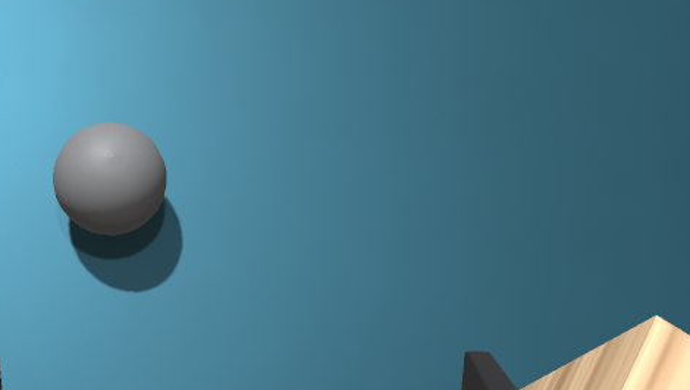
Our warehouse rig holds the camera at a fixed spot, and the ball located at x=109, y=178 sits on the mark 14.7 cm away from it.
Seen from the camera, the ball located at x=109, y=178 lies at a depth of 14.7 cm.
